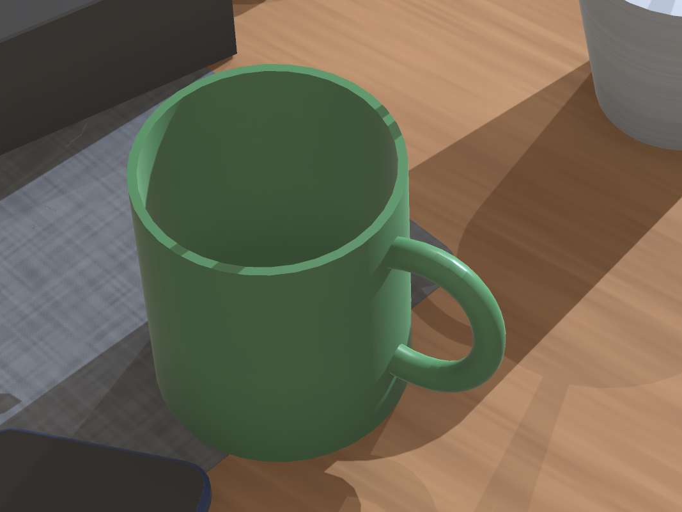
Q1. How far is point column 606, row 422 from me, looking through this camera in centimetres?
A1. The camera is 81 centimeters from point column 606, row 422.

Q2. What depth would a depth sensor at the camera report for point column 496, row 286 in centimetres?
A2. 84.6 centimeters from the camera.

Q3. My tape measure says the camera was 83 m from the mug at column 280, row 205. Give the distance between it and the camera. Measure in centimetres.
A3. 83 m can't be right. It looks like about 83.2 centimeters.

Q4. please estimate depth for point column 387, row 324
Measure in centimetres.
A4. Roughly 77.9 centimeters.

